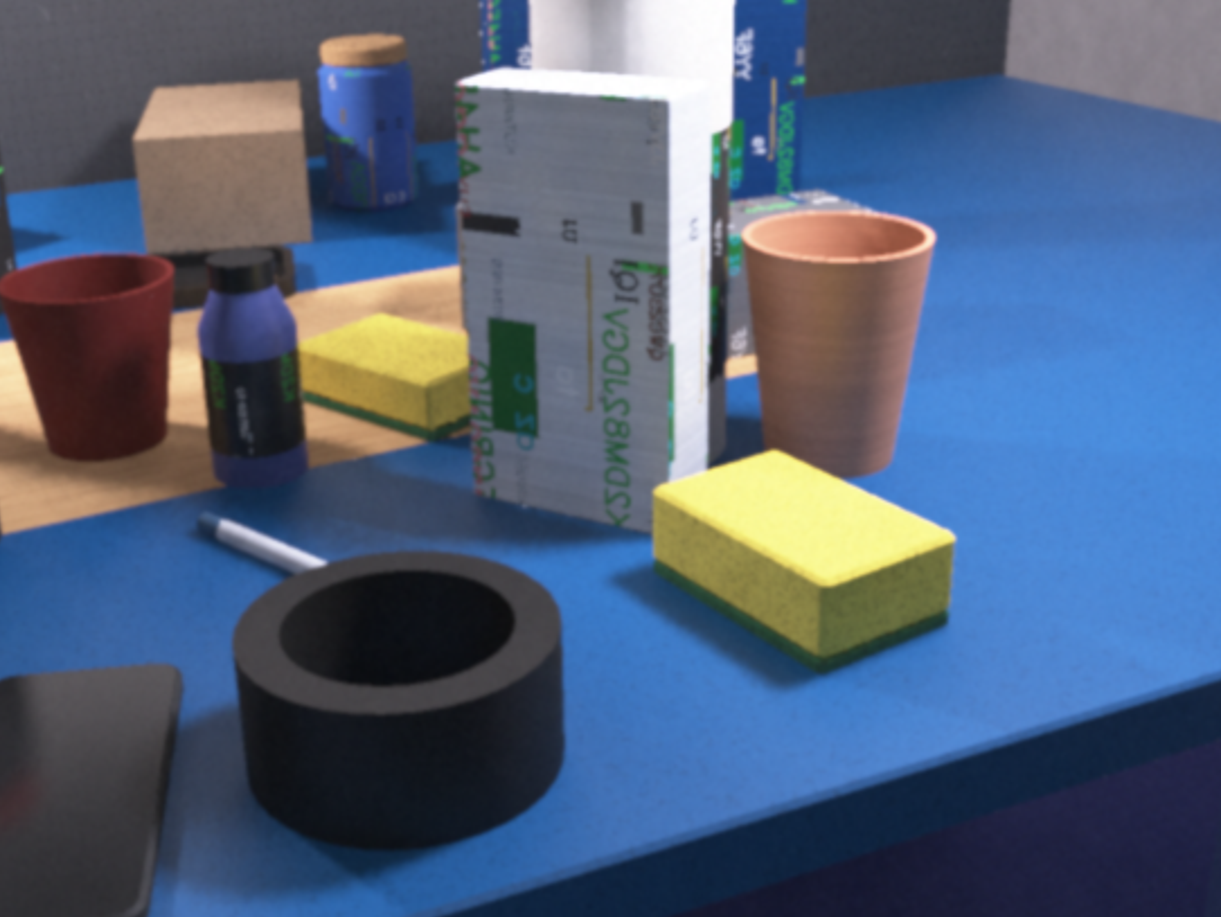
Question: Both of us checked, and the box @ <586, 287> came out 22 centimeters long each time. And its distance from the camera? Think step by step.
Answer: Real size ≈ 22.0 cm (as stated)
Endpoints: (578, 516), (583, 74)
Size in pixels = √((583 - 578)² + (516 - 74)²) = 442 px
Focal length ≈ 1580 px
Distance from the camera = focal length · real size / size in pixels = 1580 · 22.0 / 442 = 78.6 cm
